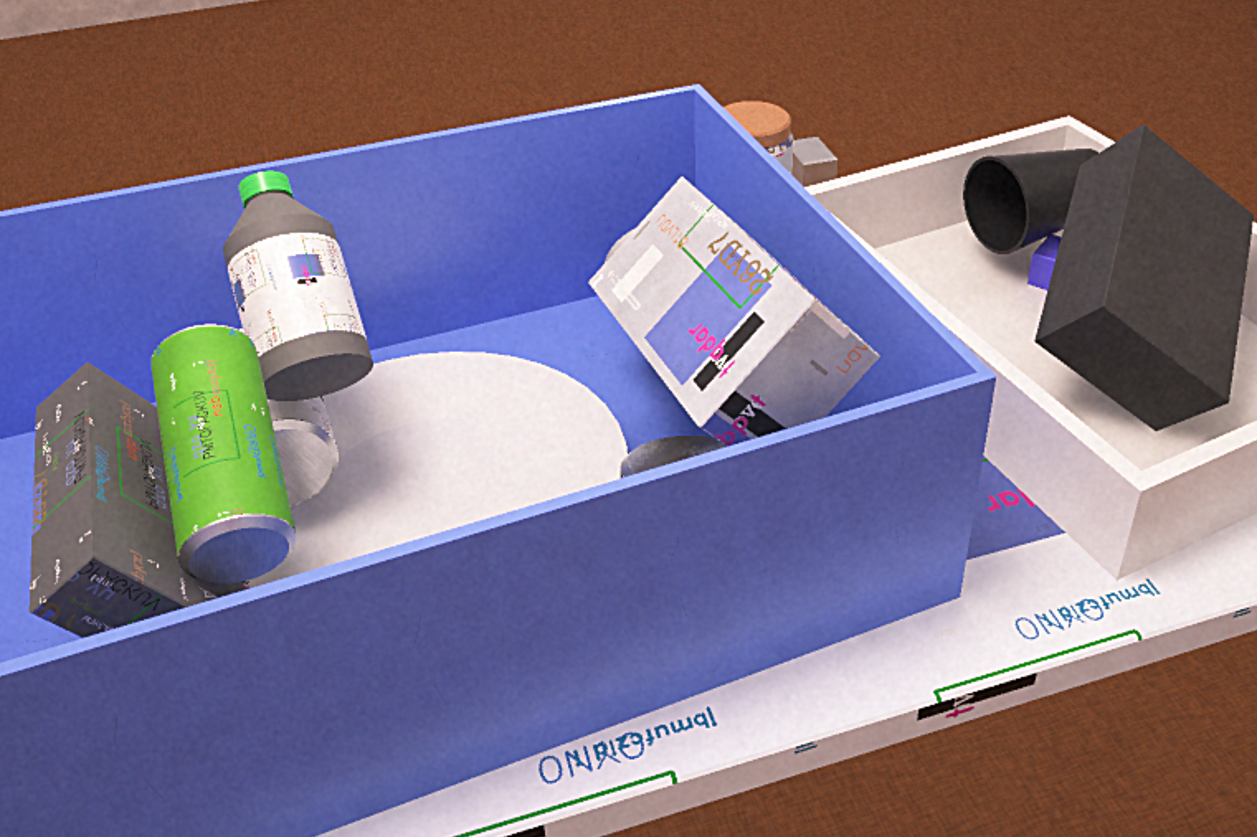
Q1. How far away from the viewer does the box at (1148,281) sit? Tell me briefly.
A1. About 32in from the camera.

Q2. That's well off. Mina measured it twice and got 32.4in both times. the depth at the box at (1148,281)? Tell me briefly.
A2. Based on your figure, 32.4in.

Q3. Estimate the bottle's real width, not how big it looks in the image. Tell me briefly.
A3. 2.5in

